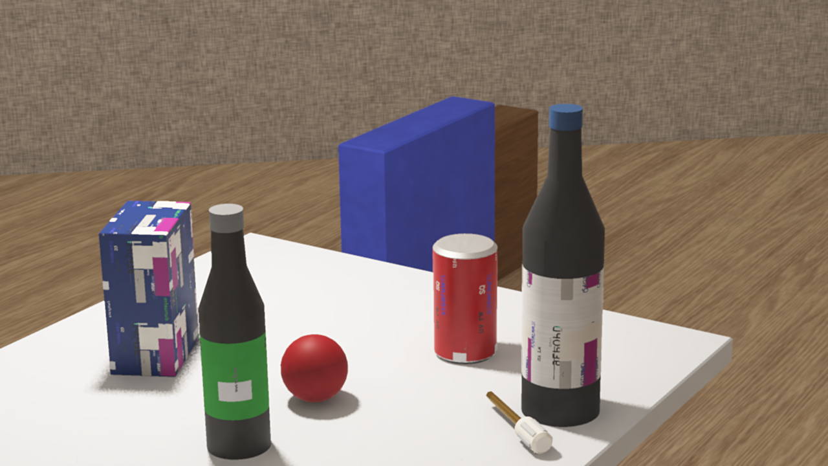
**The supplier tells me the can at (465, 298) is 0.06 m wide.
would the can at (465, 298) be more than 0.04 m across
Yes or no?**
Yes.

